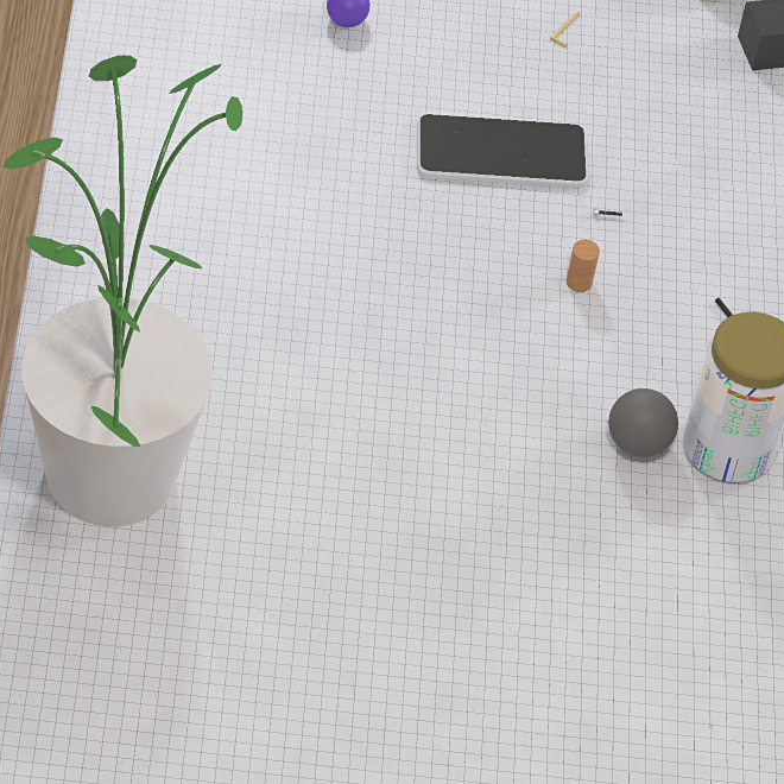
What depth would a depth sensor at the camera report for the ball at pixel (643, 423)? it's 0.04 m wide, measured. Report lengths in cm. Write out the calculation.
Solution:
Real span ≈ 4.0 cm (as stated)
Edges: (608, 422), (677, 422)
Span in the image = 677 − 608 = 69 px
Focal length ≈ 3310 px
Depth = focal length × real span ÷ span in the image = 3310 × 4.0 ÷ 69 = 191.9 cm
